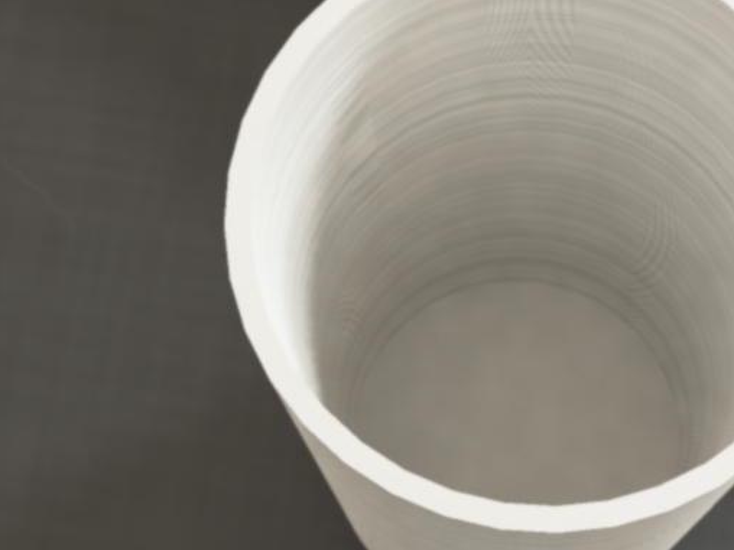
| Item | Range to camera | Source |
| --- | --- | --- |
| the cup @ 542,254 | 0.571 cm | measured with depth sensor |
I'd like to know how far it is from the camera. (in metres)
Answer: Roughly 0.571 metres. The 0.571 cm figure must have the wrong number or unit.
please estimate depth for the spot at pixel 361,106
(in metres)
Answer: 0.503 metres
